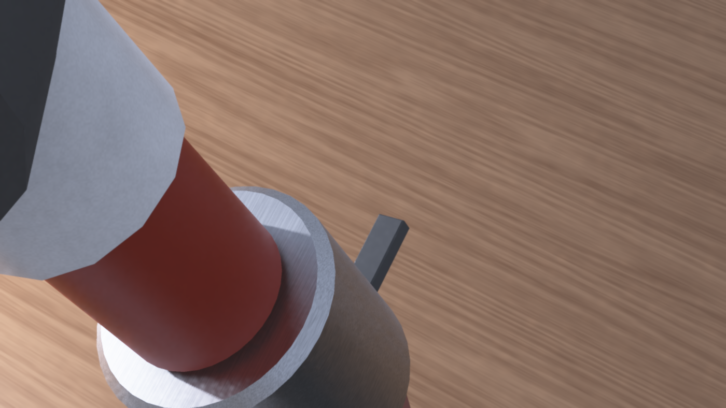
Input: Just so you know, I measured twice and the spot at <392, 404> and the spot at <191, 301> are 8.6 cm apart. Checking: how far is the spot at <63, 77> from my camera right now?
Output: It's 23.9 cm away.
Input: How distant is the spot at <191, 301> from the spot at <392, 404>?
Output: That's given as 8.6 cm.
